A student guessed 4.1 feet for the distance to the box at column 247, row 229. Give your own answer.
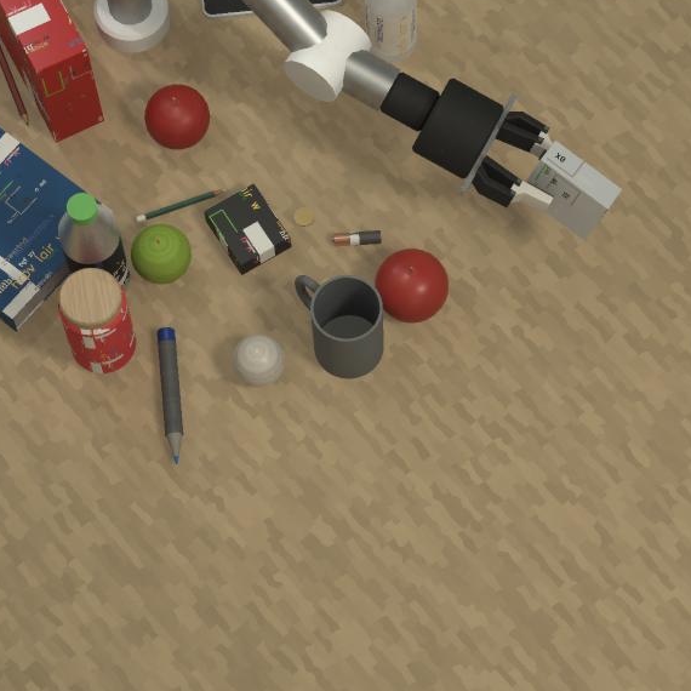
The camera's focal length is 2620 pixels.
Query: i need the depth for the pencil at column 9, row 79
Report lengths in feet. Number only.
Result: 9.4
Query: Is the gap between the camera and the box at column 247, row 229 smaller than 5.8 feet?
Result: no
